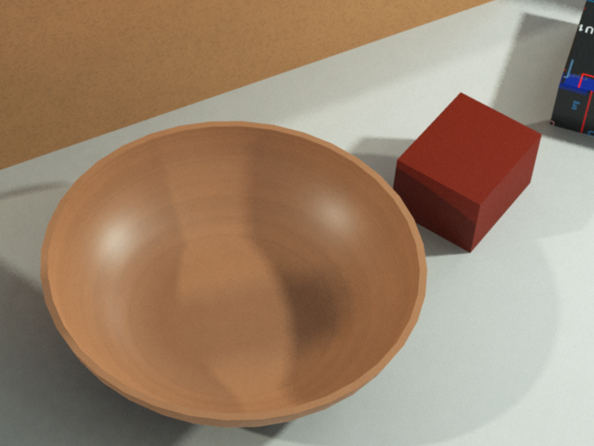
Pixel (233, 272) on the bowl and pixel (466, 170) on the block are 10.8 centimeters apart.
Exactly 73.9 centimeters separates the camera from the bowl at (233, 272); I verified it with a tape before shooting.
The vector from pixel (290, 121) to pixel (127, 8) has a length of 10.2 centimeters.
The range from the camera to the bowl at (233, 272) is 73.9 centimeters.
